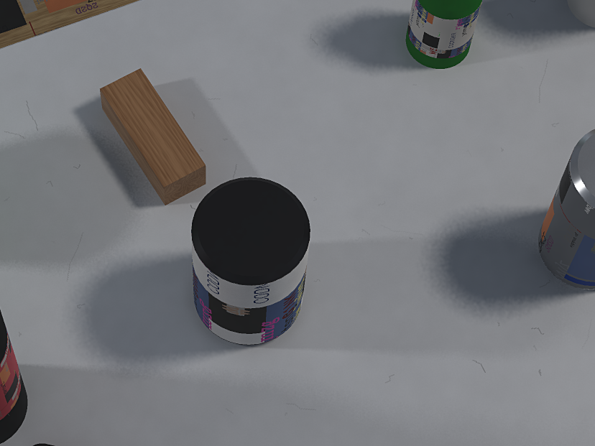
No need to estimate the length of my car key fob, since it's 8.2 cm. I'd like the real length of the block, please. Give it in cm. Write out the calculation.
Distance ≈ 113.8 cm
Opposite edges: (117, 80), (189, 192)
Span in pixels = sqrt((189 - 117)^2 + (192 - 80)^2) = 133 px
Focal length ≈ 1630 px
Actual span = distance * span in pixels / focal length = 113.8 * 133 / 1630 = 9.3 cm
